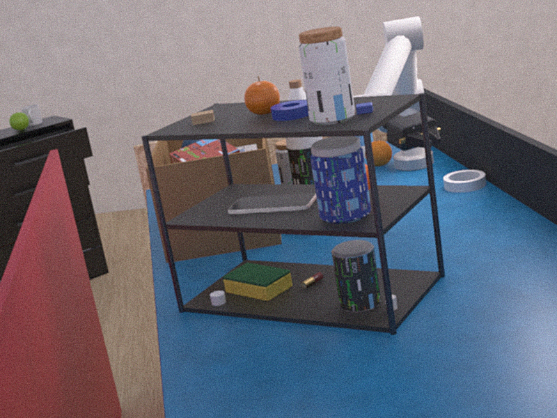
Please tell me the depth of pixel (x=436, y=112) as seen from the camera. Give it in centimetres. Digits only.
241
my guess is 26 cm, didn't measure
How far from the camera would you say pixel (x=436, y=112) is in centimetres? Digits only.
241
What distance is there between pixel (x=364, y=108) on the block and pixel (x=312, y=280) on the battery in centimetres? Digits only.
38
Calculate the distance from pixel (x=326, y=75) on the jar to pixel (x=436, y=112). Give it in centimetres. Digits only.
108
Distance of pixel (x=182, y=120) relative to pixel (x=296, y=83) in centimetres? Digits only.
49
